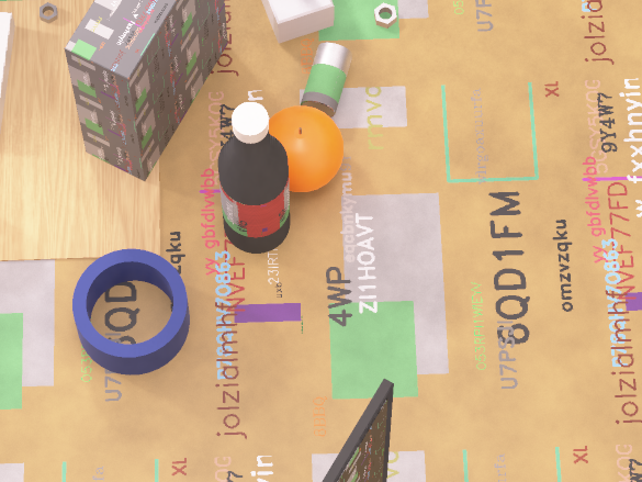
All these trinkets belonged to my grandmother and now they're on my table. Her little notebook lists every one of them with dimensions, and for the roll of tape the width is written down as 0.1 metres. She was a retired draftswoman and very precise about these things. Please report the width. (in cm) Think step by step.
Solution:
Physical size = 10.0 cm (from the question)
So the width is 10.0 cm.
